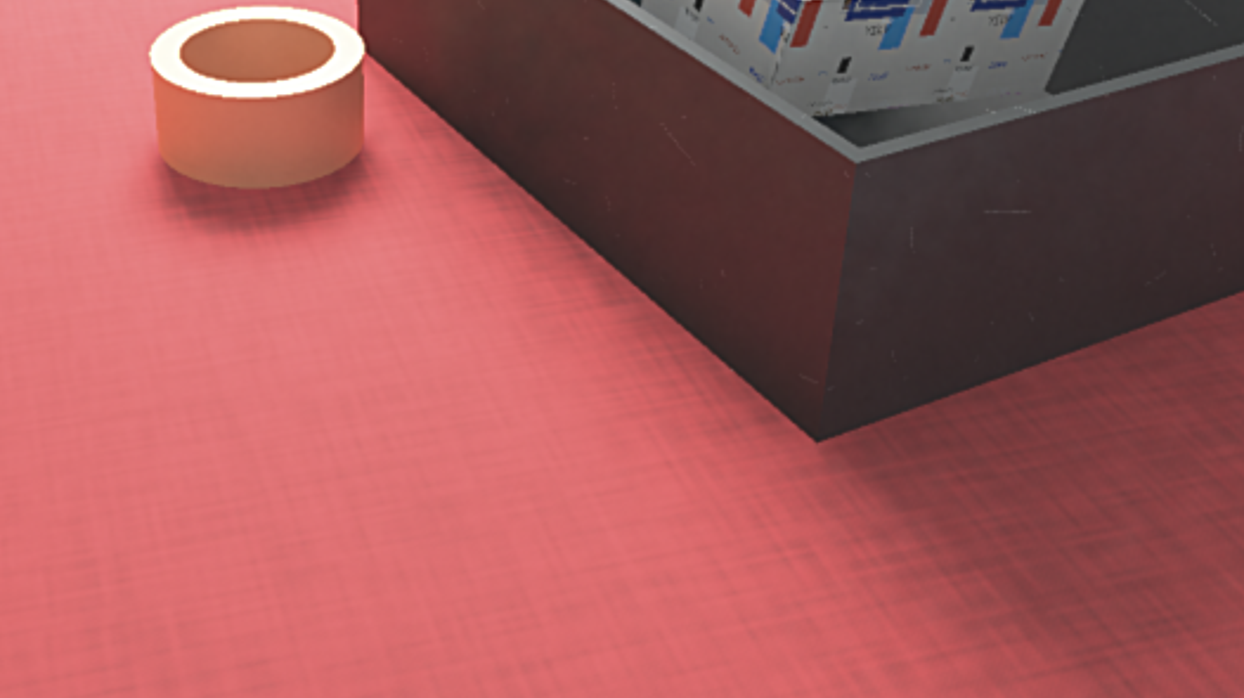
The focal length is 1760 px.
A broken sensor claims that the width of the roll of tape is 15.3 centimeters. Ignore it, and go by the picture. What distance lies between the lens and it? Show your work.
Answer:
Actual span ≈ 9.8 cm
Opposite edges: (154, 97), (363, 97)
Apparent span = 363 − 154 = 209 px
Depth = focal length × actual span ÷ apparent span = 1760 × 9.8 ÷ 209 = 82.5 cm
